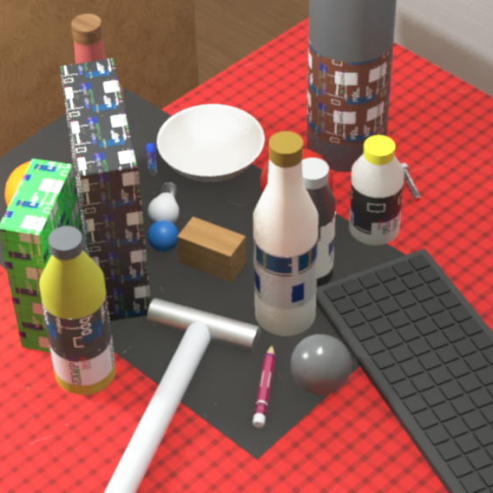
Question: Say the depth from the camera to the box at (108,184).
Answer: Approx. 1.28m

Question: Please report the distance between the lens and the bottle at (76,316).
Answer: Approx. 1.27m

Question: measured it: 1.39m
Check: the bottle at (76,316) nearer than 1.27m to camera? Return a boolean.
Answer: False

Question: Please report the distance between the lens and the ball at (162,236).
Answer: Approx. 1.59m

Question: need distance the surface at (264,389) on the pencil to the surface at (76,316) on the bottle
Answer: Approx. 0.22m

